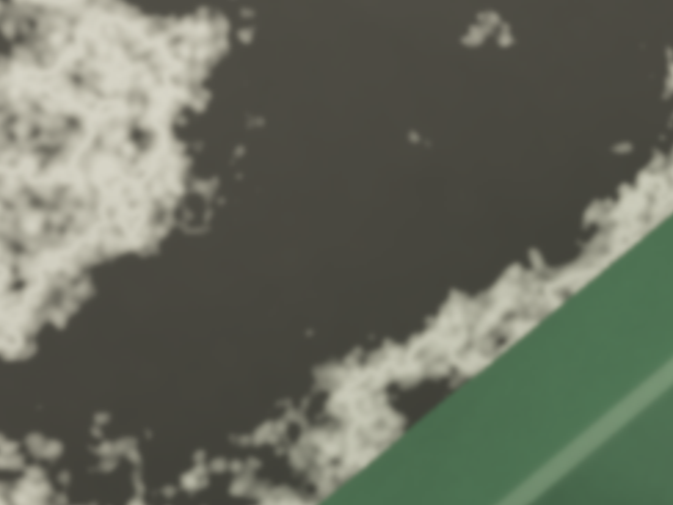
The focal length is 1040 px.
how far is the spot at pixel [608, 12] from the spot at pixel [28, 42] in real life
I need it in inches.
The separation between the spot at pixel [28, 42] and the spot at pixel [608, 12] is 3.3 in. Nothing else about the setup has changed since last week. 3.3 in.
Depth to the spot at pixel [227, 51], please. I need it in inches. Approximately 5.8 in.
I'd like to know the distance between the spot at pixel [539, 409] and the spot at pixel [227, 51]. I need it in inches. Approximately 2.6 in.
